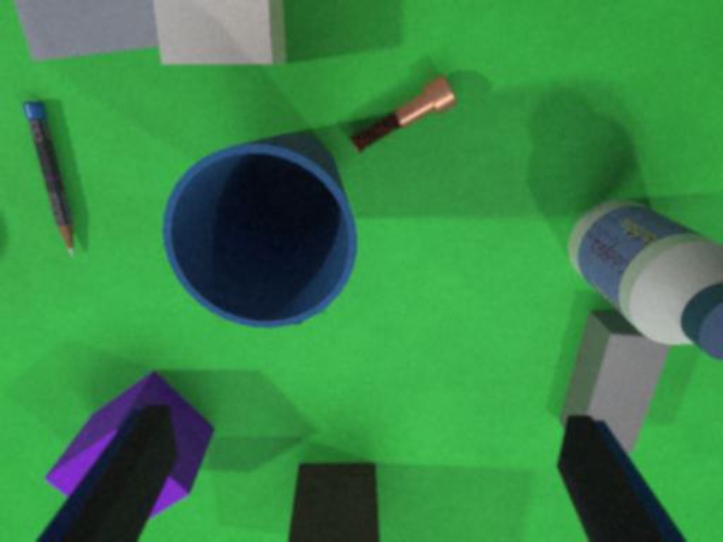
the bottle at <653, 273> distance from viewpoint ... 232 mm
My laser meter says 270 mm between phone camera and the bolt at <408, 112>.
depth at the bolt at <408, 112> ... 270 mm
